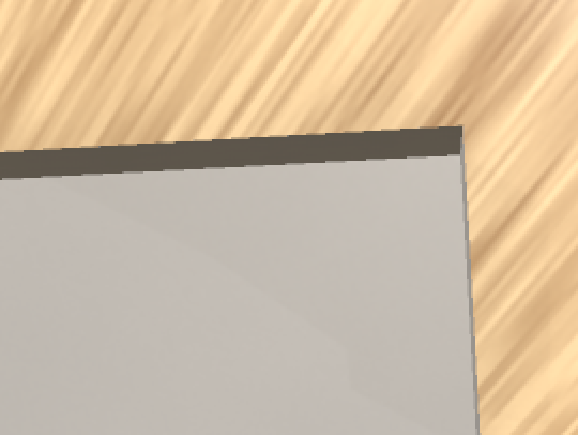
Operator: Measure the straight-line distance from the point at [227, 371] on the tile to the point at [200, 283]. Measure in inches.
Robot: 0.4
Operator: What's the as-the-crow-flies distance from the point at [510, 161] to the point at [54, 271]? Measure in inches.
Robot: 1.9
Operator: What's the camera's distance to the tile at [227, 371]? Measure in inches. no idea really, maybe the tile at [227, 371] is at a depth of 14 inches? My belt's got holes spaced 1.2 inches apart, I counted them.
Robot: 5.5
